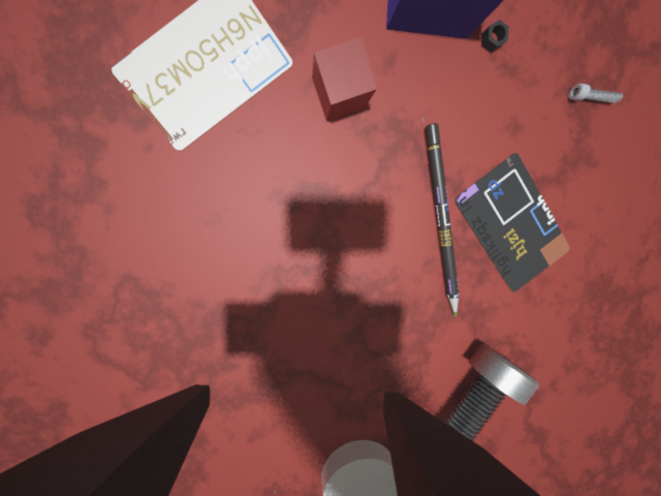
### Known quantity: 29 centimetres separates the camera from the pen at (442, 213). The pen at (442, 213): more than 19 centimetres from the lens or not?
yes

